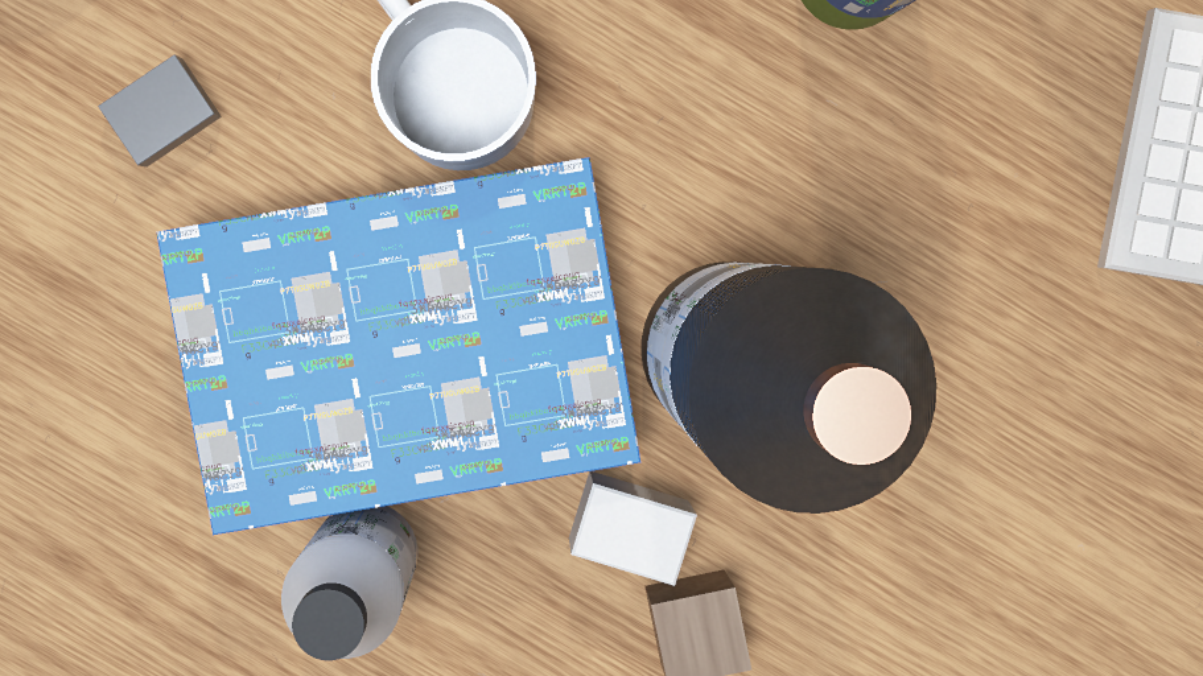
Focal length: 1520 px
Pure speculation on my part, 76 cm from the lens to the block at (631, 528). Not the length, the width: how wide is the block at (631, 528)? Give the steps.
Distance ~ 73.5 cm
Opposite edges: (578, 511), (686, 544)
Size in the image = sqrt((686 - 578)**2 + (544 - 511)**2) = 113 px
Physical size = distance * size in the image / focal length = 73.5 * 113 / 1520 = 5.5 cm
